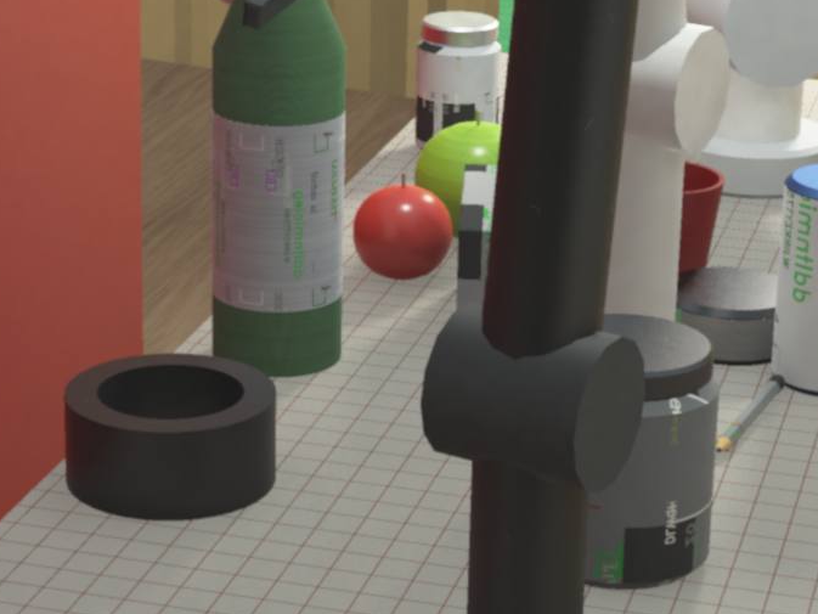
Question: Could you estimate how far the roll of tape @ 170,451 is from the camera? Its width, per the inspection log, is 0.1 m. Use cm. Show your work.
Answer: Actual size = 10.0 cm (from the question)
Endpoints: (65, 437), (275, 437)
Size in pixels = 275 - 65 = 210 px
Focal length ≈ 2520 px
Depth = focal length · actual size / size in pixels = 2520 · 10.0 / 210 = 120.0 cm
